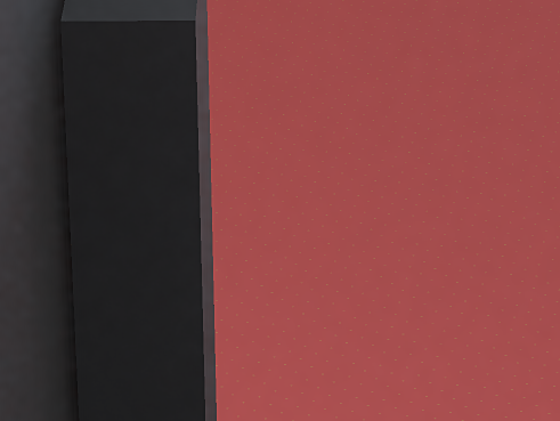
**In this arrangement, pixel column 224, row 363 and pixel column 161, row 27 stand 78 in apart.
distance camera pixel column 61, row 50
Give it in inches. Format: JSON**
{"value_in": 22.7}

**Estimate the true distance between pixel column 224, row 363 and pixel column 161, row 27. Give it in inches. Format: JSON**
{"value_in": 78}

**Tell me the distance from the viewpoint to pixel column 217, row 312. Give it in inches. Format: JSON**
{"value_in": 103}

